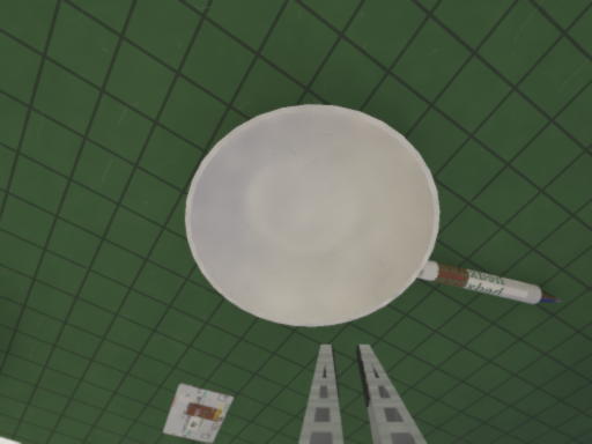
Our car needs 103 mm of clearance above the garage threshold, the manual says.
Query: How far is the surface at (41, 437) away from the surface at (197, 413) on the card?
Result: About 183 mm.
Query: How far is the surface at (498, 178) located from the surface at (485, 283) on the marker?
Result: About 78 mm.
